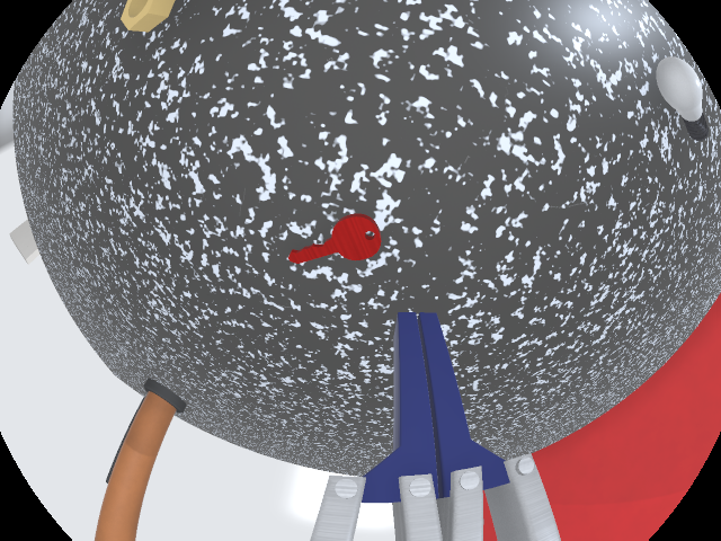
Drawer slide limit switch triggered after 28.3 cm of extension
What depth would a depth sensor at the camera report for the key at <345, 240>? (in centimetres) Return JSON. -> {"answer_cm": 9.9}
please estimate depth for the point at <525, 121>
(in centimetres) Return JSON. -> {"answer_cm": 6.5}
